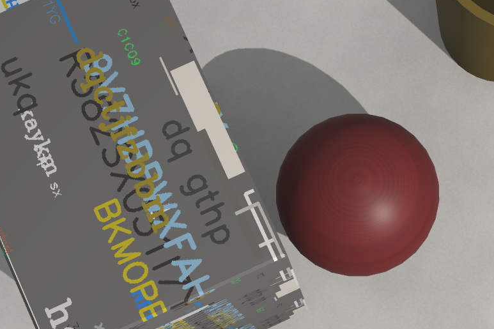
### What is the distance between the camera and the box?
12.8 in

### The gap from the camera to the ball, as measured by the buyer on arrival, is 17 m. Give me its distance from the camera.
That 17 m doesn't fit this picture. I'd estimate 17.2 in.

